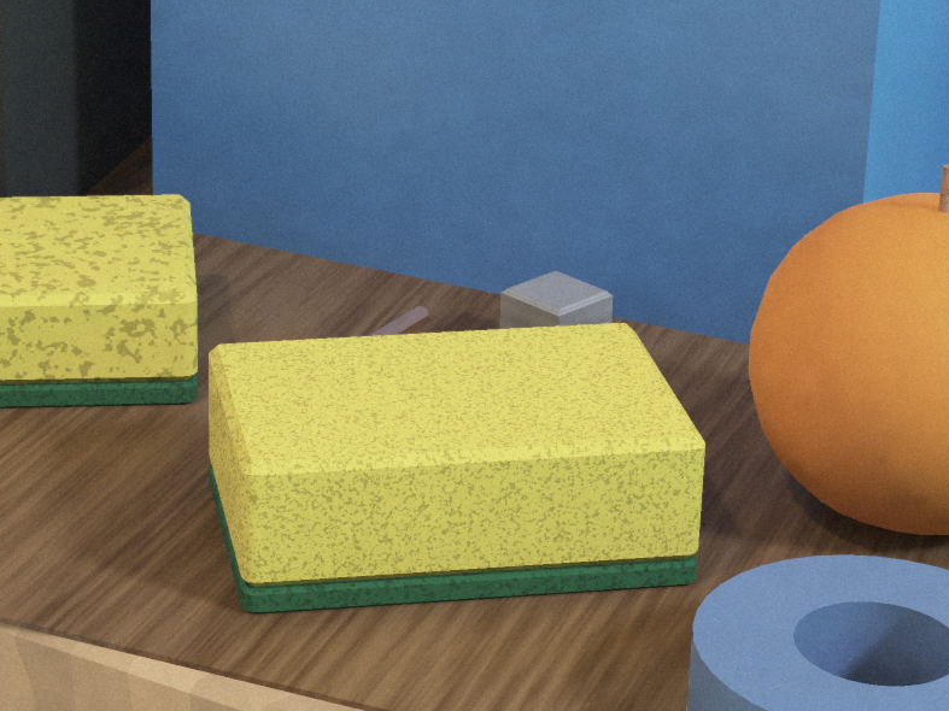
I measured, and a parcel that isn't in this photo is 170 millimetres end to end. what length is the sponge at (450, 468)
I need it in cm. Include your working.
Depth ≈ 60.6 cm
Edge pixels: (209, 480), (704, 454)
Span in pixels = √((704 - 209)² + (480 - 454)²) = 496 px
Focal length ≈ 2830 px
Physical span = depth × span in pixels / focal length = 60.6 × 496 / 2830 = 10.6 cm
